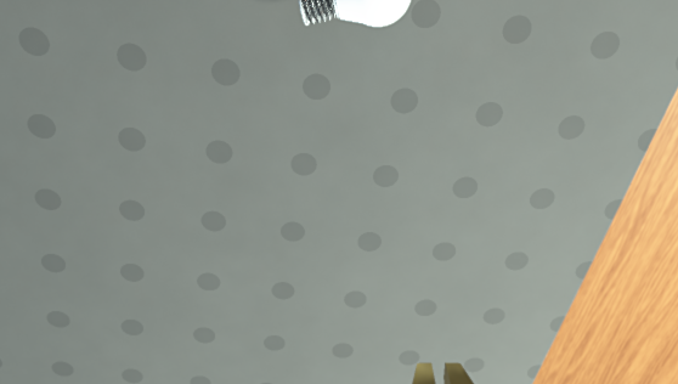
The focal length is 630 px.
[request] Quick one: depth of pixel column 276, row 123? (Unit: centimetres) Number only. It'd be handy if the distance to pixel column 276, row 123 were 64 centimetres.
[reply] 34.6
